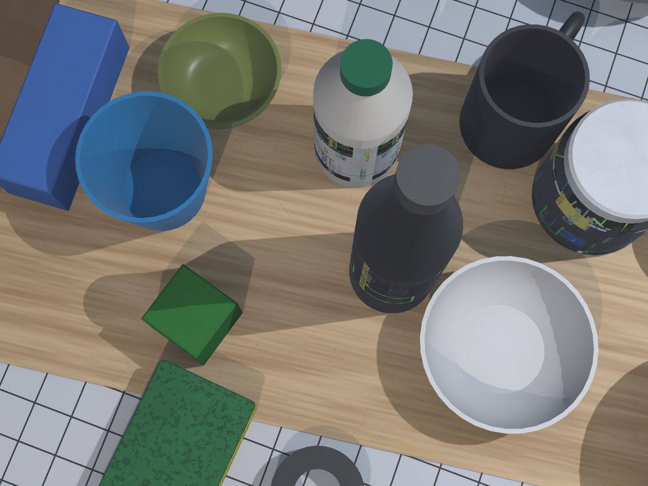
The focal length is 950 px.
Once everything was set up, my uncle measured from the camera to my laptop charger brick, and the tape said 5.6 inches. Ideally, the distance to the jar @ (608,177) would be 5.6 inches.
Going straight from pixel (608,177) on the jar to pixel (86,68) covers 13.9 inches.
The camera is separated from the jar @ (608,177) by 23 inches.
